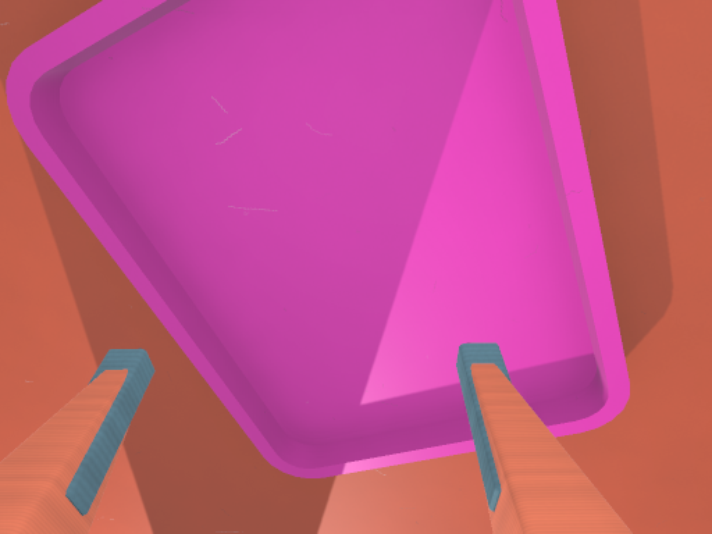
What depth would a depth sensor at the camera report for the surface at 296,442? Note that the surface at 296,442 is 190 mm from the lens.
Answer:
190 mm
